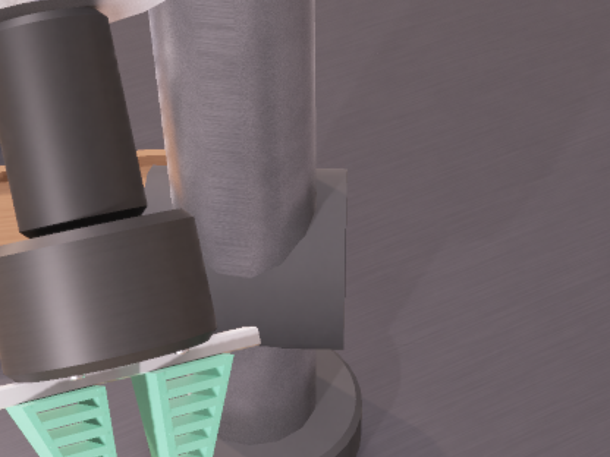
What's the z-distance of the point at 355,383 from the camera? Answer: 97.5 centimetres
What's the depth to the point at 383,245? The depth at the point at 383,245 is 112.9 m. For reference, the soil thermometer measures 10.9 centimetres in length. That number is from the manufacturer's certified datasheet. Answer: 112.9 m can't be right. It looks like about 112.9 centimetres.
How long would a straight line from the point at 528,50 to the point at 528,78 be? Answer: 4.3 centimetres
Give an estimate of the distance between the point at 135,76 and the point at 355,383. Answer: 43.5 centimetres
